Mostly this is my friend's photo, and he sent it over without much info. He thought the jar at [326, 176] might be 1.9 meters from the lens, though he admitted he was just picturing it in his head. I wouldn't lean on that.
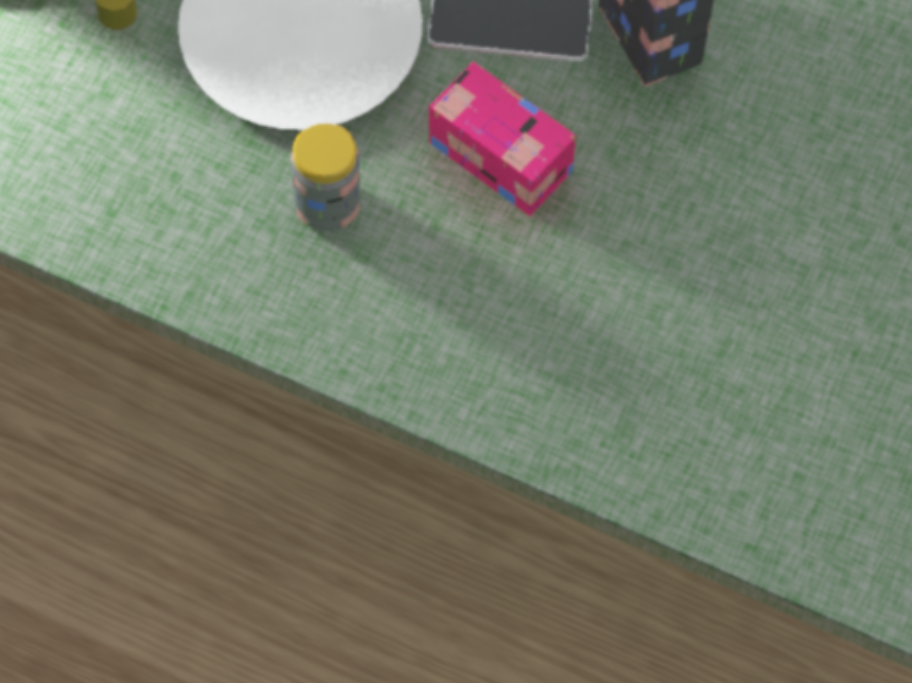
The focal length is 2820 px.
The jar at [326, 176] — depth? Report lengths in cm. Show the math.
Physical size ~ 5.8 cm
Edge pixels: (293, 178), (358, 175)
Apparent size = sqrt((358 - 293)**2 + (178 - 175)**2) = 65 px
Depth = focal length * physical size / apparent size = 2820 * 5.8 / 65 = 251.6 cm
